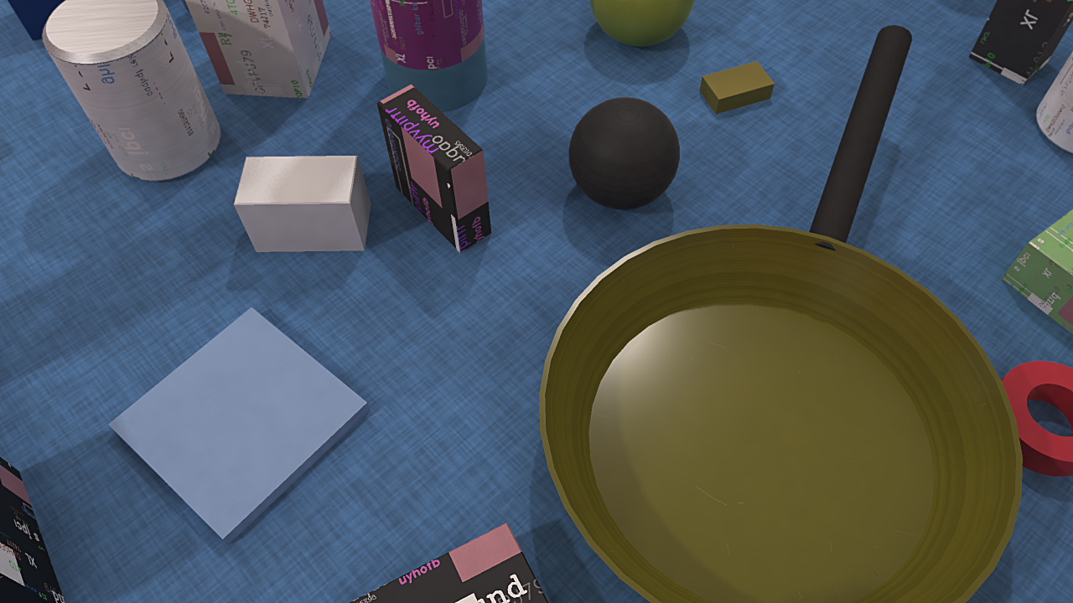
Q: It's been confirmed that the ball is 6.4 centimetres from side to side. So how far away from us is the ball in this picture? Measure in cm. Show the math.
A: Real span ≈ 6.4 cm (your figure)
Edges: (568, 153), (679, 153)
Span in the image = 679 - 568 = 111 px
Focal length ≈ 850 px
Depth = focal length · real span / span in the image = 850 · 6.4 / 111 = 49.0 cm
